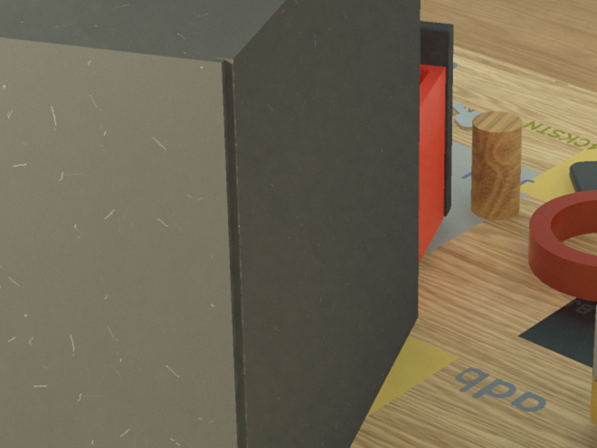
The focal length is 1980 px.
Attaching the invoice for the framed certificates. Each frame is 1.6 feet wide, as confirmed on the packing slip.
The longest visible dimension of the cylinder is 0.2 feet.
